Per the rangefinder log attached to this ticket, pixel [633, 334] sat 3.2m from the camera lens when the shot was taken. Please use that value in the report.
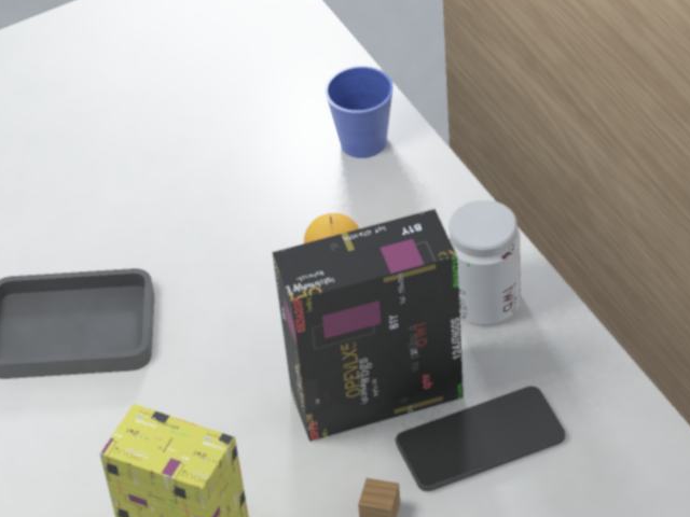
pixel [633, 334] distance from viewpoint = 3.2m
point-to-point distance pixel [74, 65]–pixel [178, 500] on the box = 0.88m
